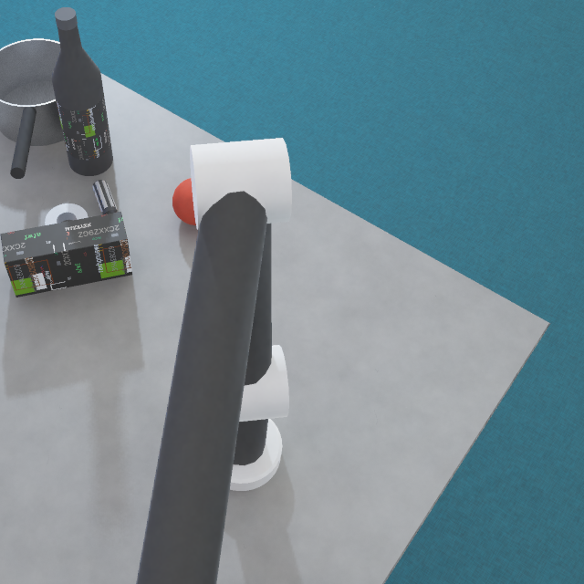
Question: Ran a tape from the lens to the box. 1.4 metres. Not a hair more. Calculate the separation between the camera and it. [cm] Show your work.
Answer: Depth = 140.0 cm (from the question)
There's nothing to calculate: the depth is 140.0 cm.
